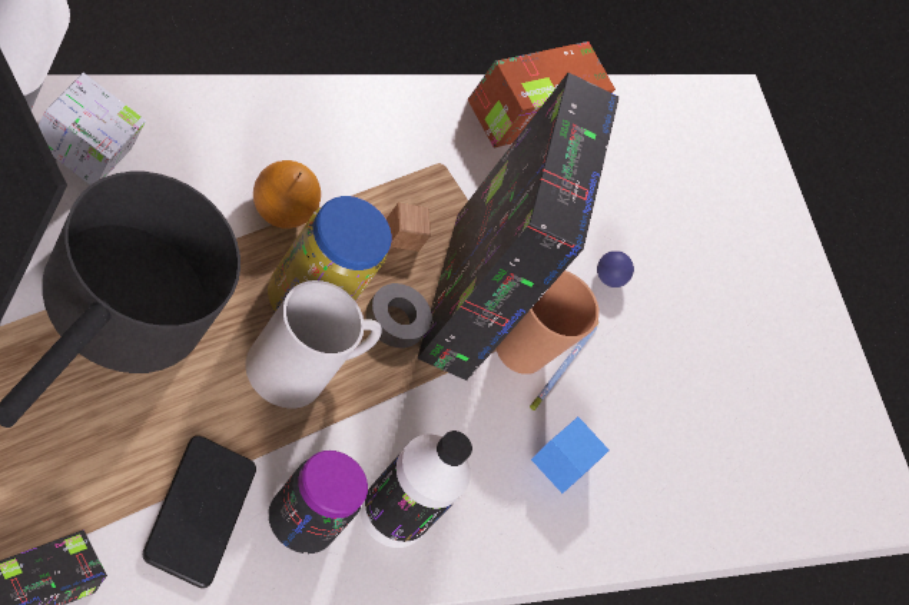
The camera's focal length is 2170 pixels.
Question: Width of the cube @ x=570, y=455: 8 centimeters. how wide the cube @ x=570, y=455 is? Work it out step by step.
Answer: Real size = 8.0 cm (from the question)
There's nothing to calculate: the width is 8.0 cm.
